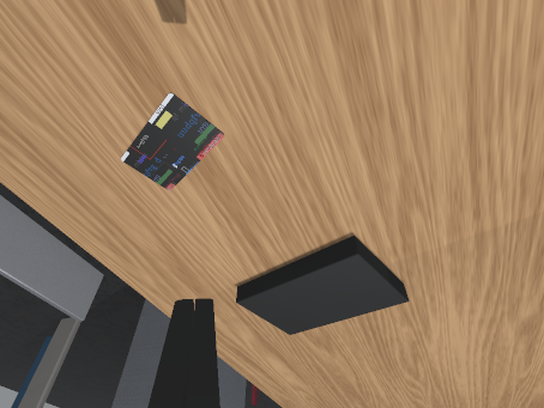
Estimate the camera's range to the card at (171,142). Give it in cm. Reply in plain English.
I'd say 26.5 cm.

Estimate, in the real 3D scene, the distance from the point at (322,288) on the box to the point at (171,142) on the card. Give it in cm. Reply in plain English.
Somewhere around 23 cm.

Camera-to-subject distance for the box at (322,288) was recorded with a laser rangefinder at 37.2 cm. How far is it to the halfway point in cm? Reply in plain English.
That would be 18.6 cm.

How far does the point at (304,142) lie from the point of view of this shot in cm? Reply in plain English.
Depth: 26.8 cm.

